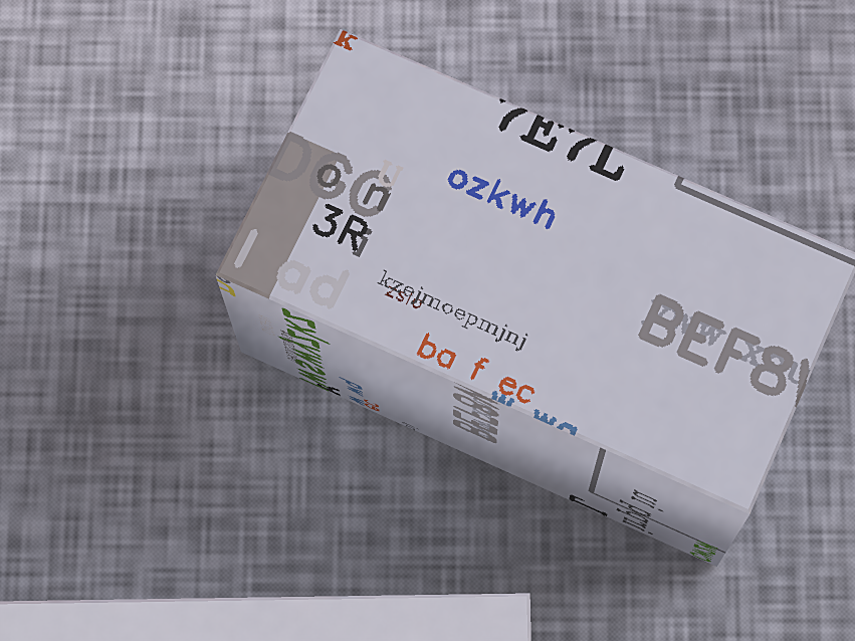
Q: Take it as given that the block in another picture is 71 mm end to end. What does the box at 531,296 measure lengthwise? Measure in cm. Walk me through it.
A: Depth ≈ 57.8 cm
Opposite edges: (263, 182), (793, 412)
Apparent size = √((793 - 263)² + (412 - 182)²) = 578 px
Focal length ≈ 2440 px
Physical size = depth · apparent size / focal length = 57.8 · 578 / 2440 = 13.7 cm
